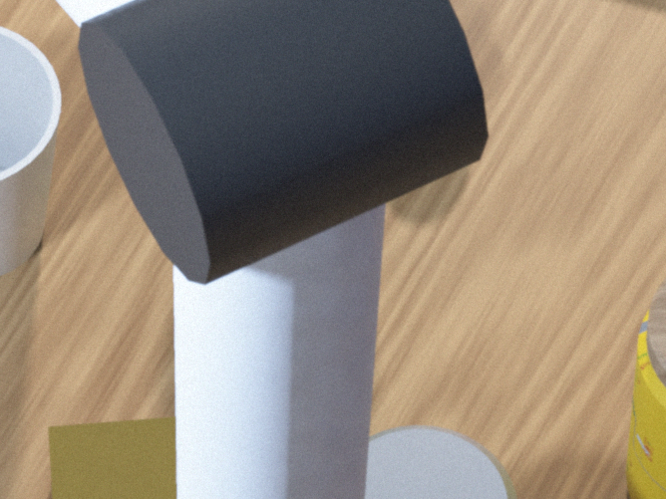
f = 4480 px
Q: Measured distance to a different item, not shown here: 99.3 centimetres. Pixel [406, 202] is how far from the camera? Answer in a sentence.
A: It's about 186 centimetres away.
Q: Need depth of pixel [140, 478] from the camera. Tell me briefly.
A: Around 175.2 centimetres.
